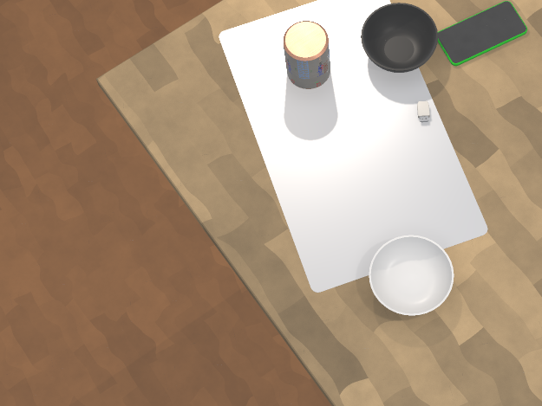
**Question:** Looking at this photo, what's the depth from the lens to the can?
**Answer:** 2.24 metres

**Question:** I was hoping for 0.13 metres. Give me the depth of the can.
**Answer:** 2.24 metres

